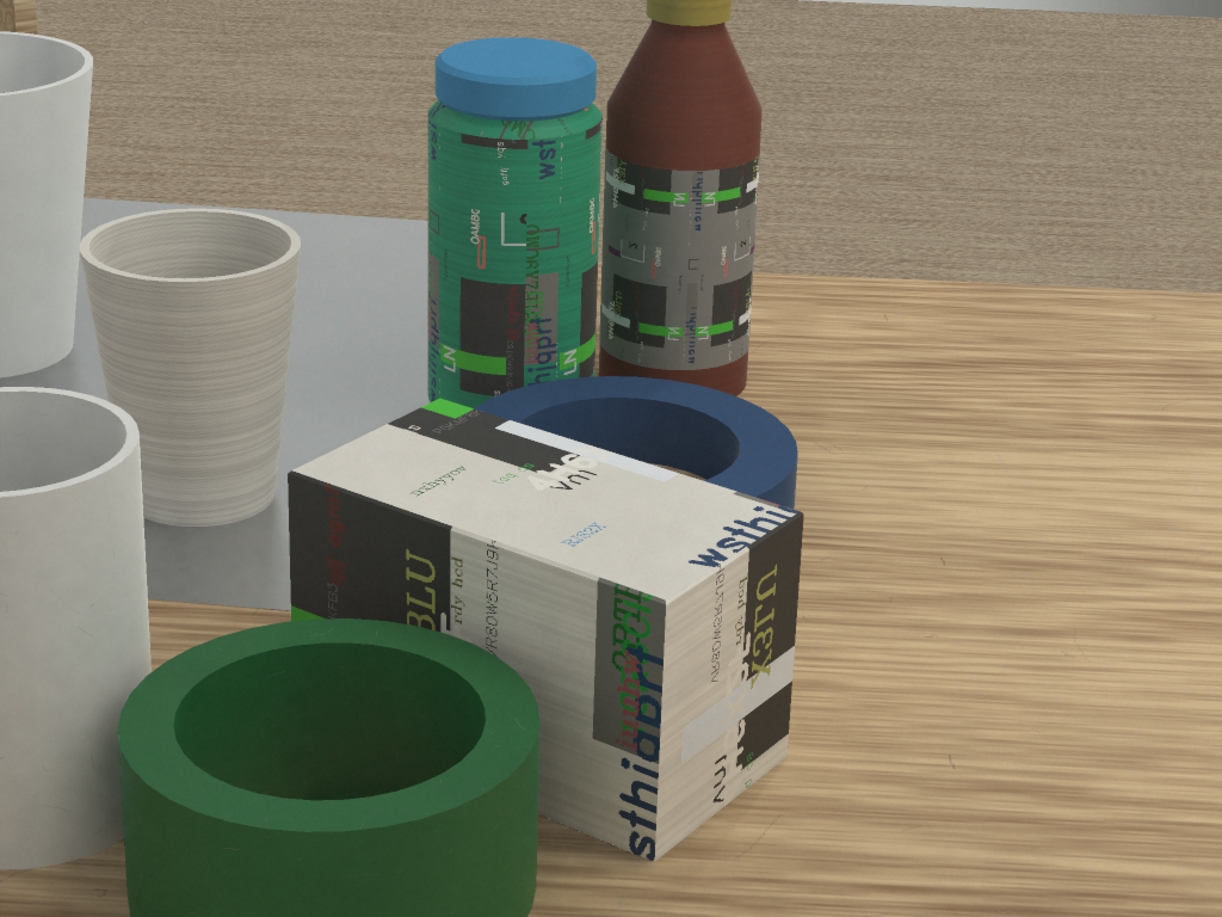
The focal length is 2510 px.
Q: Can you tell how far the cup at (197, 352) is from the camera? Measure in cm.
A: 78.3 centimeters
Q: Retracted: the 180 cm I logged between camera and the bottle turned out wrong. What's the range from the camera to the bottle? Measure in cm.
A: 88.6 centimeters
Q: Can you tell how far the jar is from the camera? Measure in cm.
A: 84.8 centimeters
